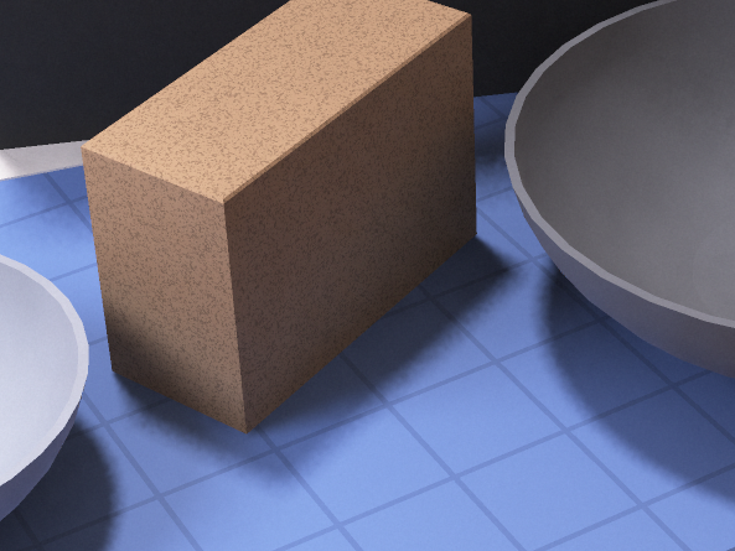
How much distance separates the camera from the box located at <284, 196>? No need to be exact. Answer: 65 cm.
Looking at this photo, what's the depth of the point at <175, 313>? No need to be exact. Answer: 67 cm.
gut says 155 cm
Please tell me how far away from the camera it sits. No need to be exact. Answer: 67 cm.
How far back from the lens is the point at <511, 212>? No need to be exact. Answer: 77 cm.
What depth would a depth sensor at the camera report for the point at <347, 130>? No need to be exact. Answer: 67 cm.
